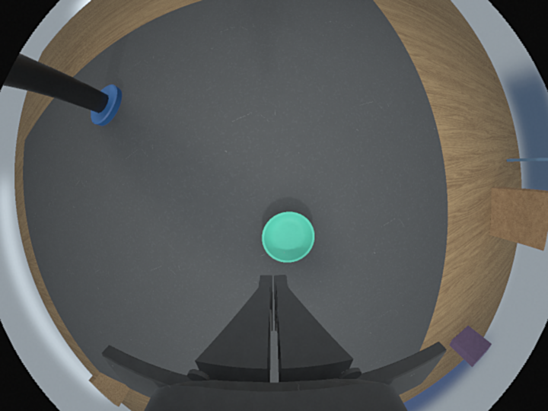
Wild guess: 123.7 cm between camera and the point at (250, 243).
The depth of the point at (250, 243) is 27.5 cm.
